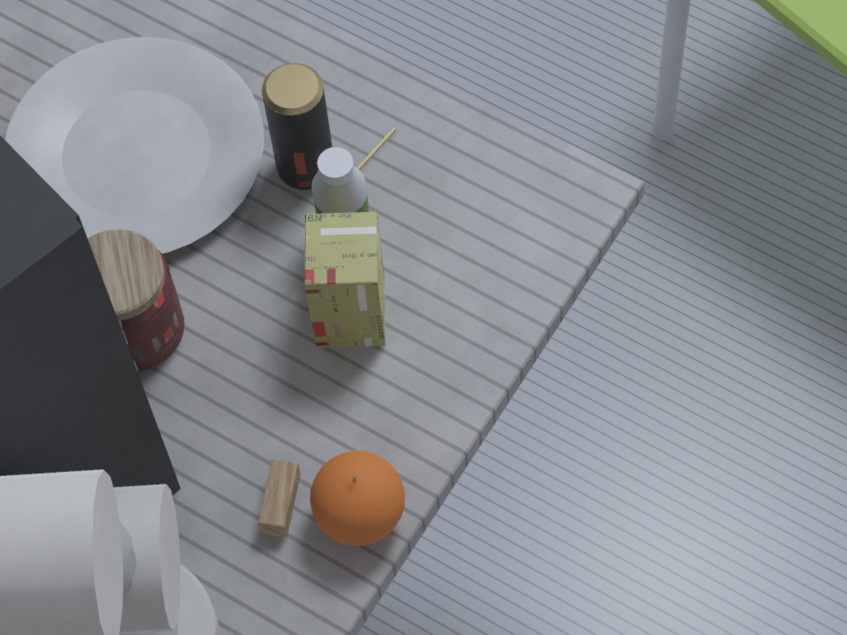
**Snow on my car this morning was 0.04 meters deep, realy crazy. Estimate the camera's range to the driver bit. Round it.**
1.9 meters.

